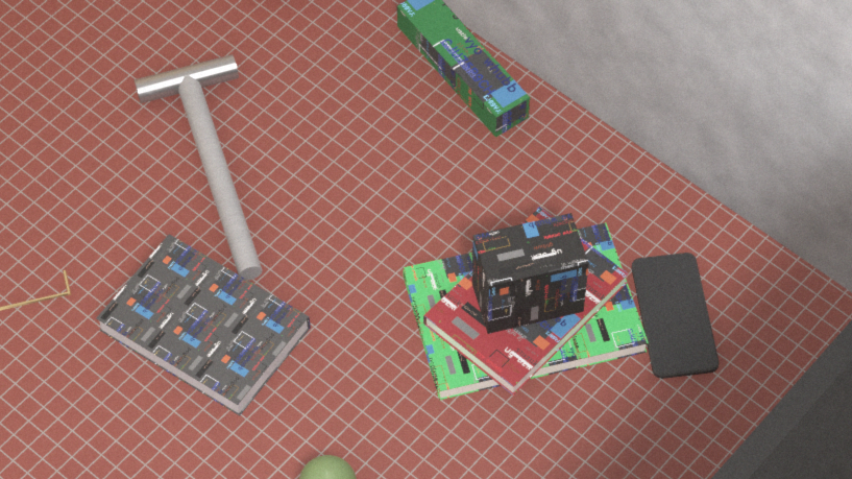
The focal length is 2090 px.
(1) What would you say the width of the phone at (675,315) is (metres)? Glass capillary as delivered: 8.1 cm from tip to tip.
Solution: 0.07 m
